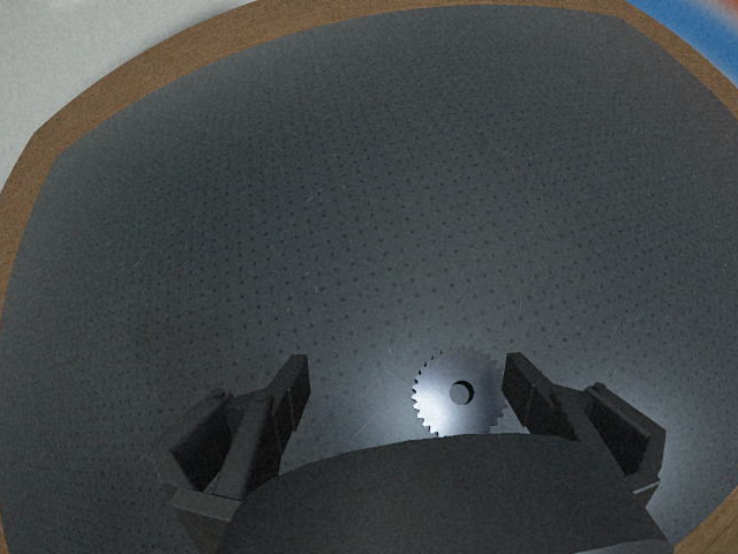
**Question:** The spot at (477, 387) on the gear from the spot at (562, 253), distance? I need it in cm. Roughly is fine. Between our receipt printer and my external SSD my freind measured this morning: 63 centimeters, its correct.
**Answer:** ~11 centimeters

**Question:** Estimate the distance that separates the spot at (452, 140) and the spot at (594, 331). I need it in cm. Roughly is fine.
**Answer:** ~17 centimeters

